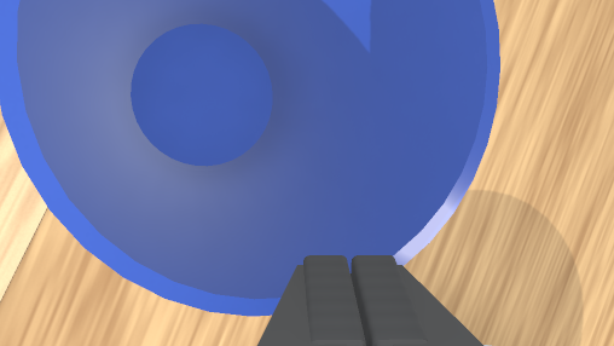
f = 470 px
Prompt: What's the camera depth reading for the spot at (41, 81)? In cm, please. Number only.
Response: 7.3

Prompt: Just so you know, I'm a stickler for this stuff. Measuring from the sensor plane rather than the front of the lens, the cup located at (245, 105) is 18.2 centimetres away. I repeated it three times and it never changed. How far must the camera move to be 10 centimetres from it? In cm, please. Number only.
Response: 8.2

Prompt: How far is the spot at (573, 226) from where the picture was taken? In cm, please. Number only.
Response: 25.3

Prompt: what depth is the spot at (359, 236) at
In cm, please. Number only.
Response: 9.7

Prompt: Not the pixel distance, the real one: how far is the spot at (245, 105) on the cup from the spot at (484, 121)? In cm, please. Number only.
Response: 10.9

